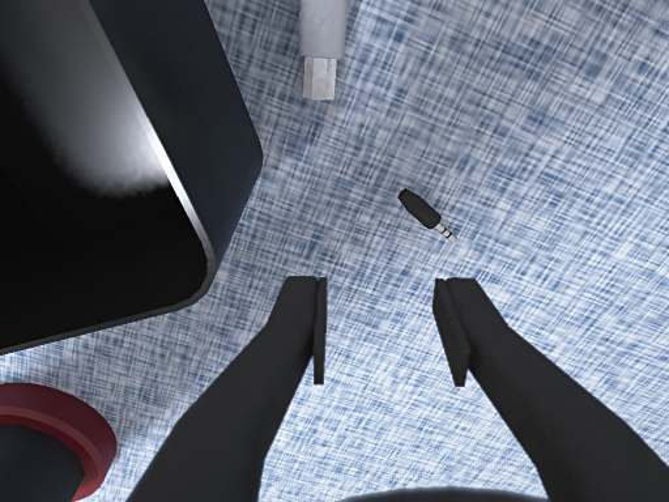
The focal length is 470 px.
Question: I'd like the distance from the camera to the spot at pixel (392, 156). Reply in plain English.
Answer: Relative to the camera, the spot at pixel (392, 156) sits at a depth of 199 millimetres.

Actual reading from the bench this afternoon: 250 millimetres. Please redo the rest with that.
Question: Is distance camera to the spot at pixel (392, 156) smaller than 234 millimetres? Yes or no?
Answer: No

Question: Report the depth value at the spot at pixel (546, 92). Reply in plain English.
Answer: The spot at pixel (546, 92) has a depth from the camera of 232 millimetres.

